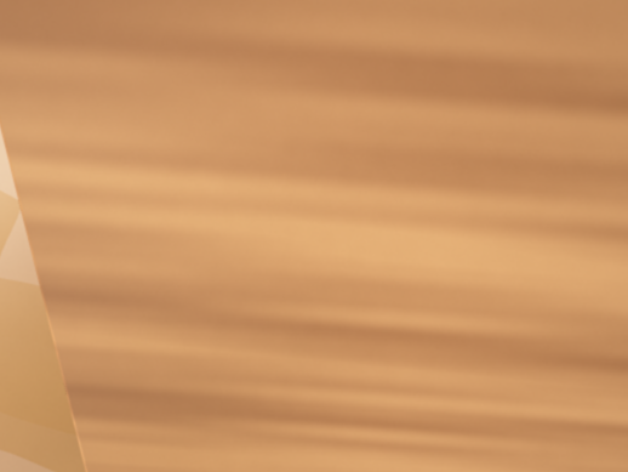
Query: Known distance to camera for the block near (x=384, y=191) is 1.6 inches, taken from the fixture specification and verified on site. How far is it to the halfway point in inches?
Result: It works out to 0.8 inches.
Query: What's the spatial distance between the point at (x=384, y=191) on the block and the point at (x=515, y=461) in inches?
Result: It comes to 1.4 inches.
